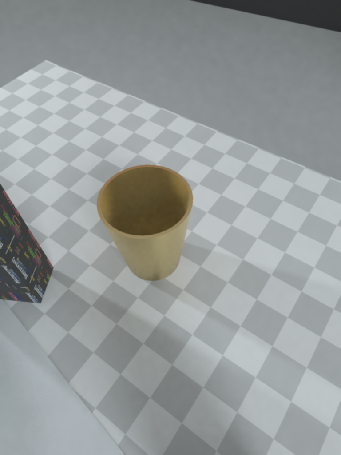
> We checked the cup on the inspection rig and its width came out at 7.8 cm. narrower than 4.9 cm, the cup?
no
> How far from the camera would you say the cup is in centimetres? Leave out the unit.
36.5
